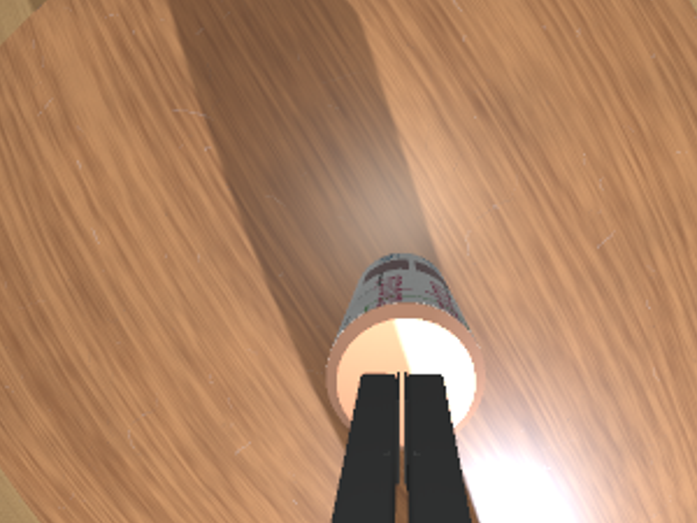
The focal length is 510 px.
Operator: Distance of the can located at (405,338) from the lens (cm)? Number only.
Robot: 15.7
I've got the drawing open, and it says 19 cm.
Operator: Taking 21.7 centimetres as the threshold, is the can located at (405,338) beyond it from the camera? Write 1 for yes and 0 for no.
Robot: 0
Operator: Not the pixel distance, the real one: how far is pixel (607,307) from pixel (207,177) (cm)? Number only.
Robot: 30.8
